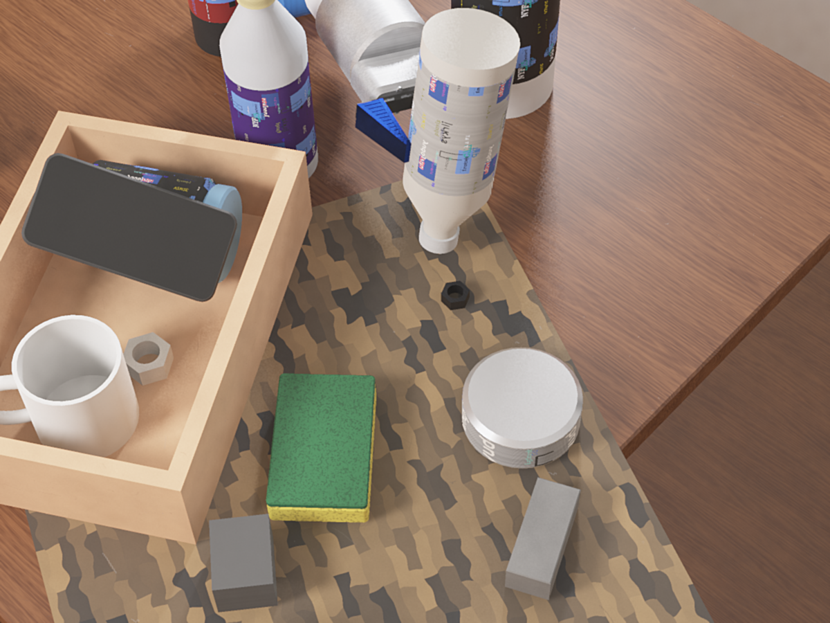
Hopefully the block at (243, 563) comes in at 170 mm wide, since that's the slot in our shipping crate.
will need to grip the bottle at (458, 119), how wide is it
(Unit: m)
0.065

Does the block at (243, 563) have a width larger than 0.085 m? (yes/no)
no

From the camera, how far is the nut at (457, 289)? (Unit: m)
1.152

